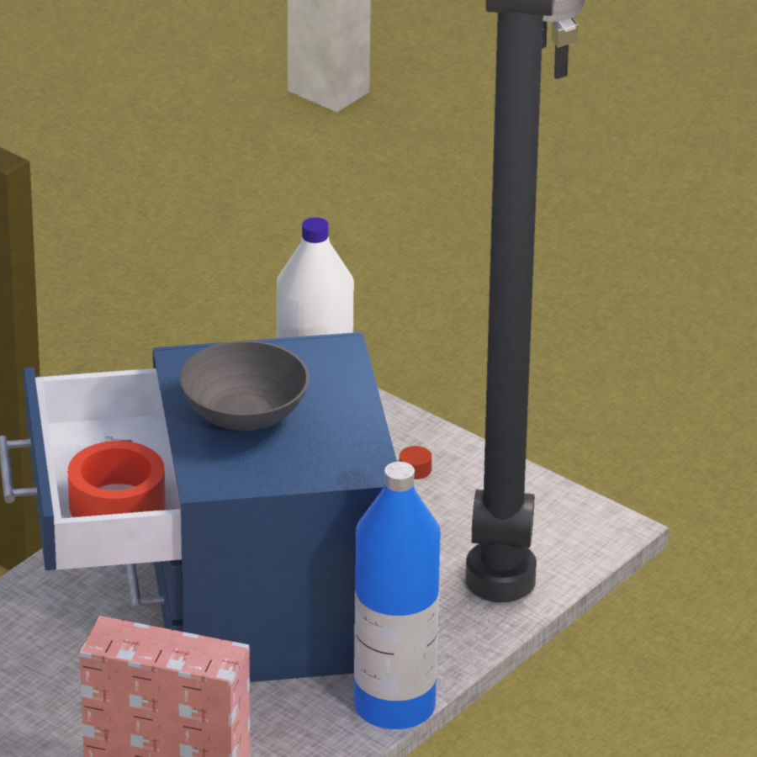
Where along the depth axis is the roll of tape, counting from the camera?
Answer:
403 cm
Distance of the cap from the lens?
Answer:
433 cm
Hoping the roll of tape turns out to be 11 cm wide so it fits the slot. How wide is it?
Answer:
10 cm
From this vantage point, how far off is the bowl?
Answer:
405 cm
